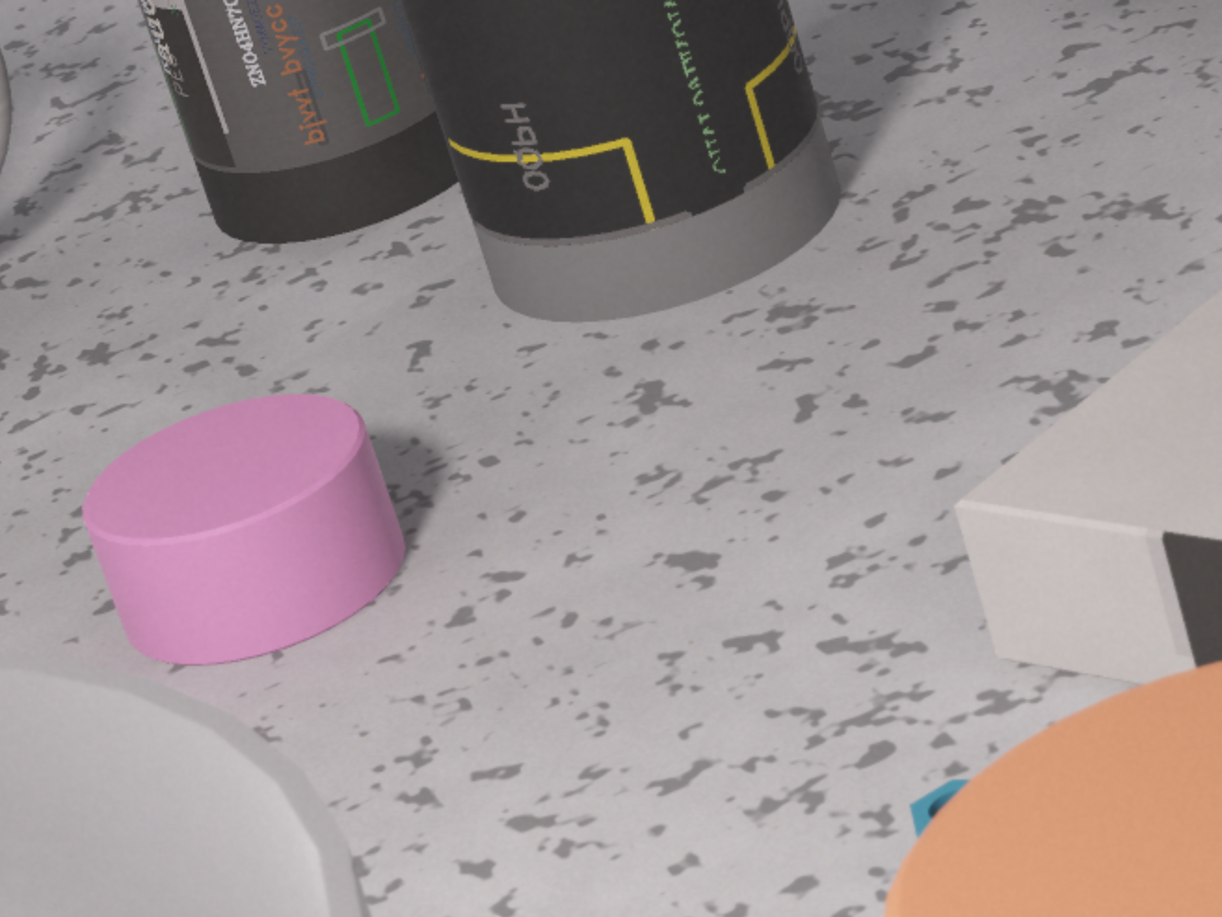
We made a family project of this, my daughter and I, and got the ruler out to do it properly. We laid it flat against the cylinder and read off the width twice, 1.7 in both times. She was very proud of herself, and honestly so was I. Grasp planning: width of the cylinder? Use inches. 1.7 in
